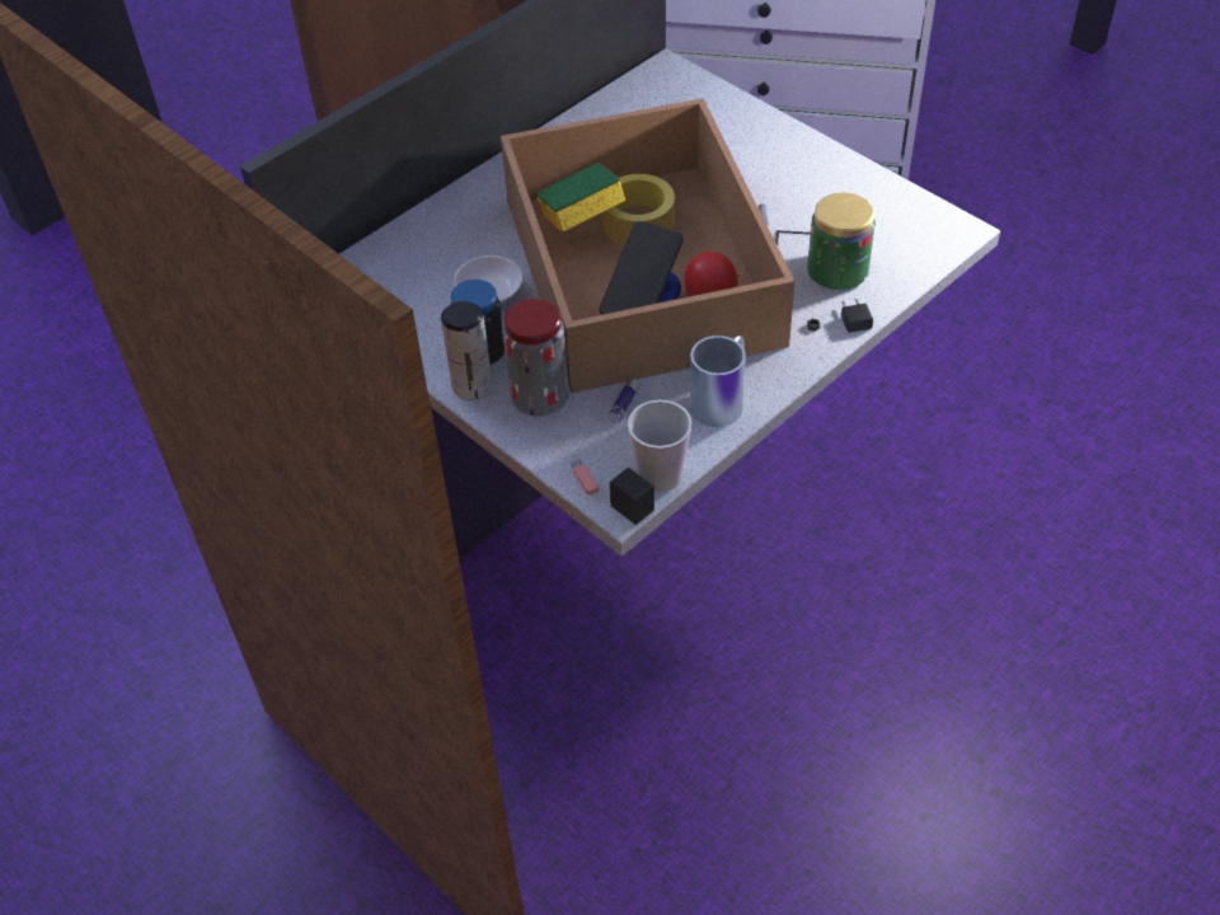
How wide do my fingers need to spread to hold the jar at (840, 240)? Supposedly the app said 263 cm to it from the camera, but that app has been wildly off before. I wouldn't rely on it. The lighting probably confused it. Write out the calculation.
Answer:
Distance from the camera ~ 200.6 cm
Edge pixels: (809, 237), (872, 244)
Size in pixels = sqrt((872 - 809)**2 + (244 - 237)**2) = 63 px
Focal length ~ 1490 px
Real size = distance from the camera * size in pixels / focal length = 200.6 * 63 / 1490 = 8.5 cm
